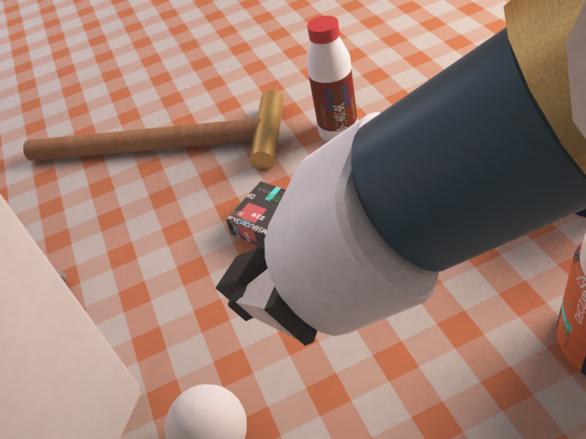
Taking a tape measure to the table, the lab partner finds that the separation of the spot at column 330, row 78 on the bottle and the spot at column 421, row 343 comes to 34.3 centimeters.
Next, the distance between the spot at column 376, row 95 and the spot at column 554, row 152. Around 67.6 centimeters
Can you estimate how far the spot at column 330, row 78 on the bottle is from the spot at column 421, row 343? 34.3 centimeters
